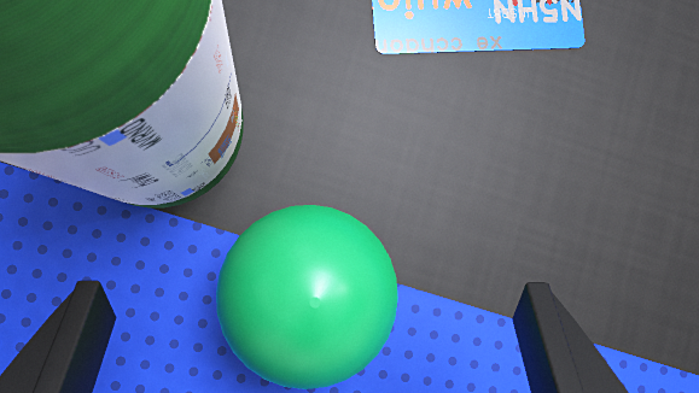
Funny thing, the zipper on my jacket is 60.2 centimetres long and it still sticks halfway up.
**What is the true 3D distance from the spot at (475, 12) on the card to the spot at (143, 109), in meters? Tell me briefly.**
I get 0.17 meters.

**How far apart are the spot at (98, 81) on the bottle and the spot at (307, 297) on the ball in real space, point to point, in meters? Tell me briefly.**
approx 0.093 meters

